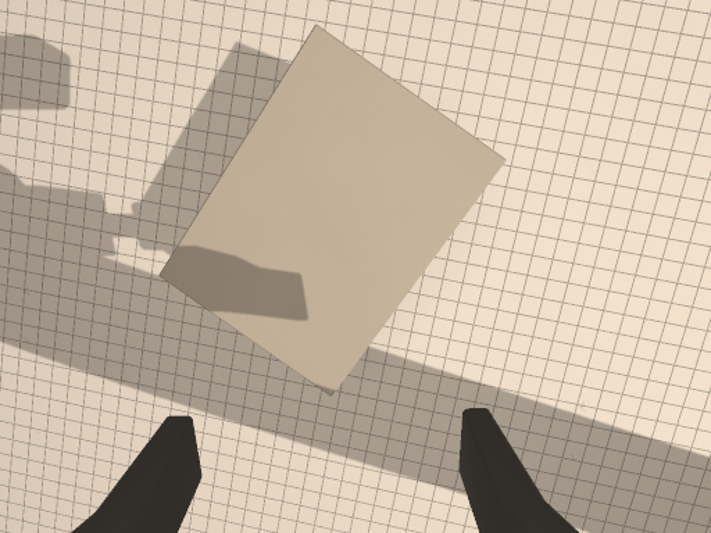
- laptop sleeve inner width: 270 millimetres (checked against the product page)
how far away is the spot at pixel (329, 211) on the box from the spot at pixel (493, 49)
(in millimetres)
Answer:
The vector from the spot at pixel (329, 211) on the box to the spot at pixel (493, 49) has a length of 142 millimetres.
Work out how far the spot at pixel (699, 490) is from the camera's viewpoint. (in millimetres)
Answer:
Relative to the camera, the spot at pixel (699, 490) sits at a depth of 249 millimetres.
